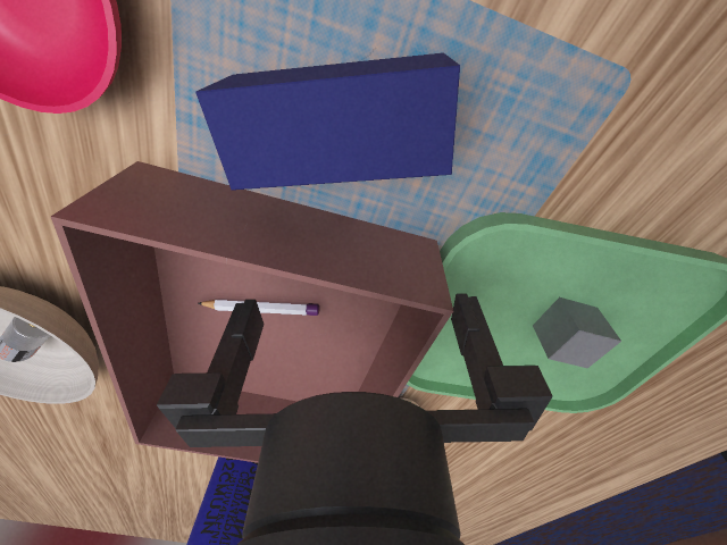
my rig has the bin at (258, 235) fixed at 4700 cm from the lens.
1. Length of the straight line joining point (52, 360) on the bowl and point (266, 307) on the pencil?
22.8 cm.
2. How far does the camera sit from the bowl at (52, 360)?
30.3 cm.
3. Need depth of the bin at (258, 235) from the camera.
Roughly 16.8 cm. The 4700 cm figure must have the wrong number or unit.
